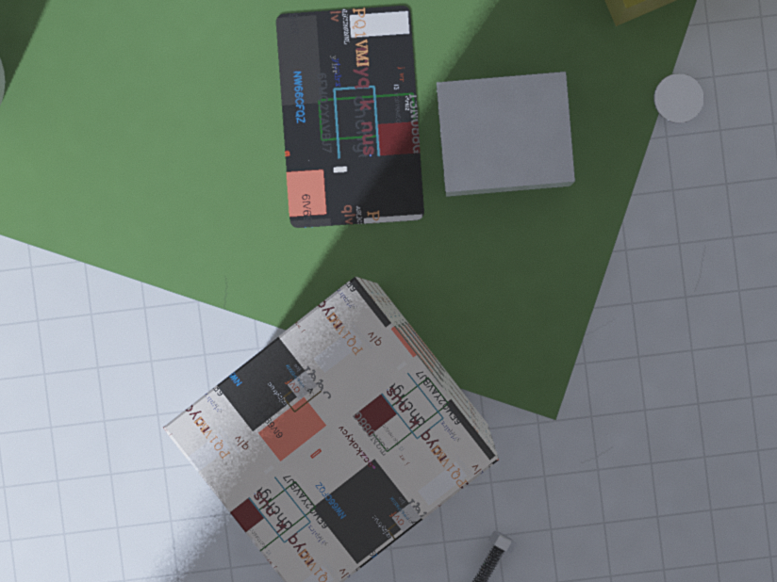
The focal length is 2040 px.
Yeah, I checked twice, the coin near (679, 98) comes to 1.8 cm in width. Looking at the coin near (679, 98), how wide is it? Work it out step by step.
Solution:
Actual size ≈ 1.8 cm, as given
So the width is 1.8 cm.
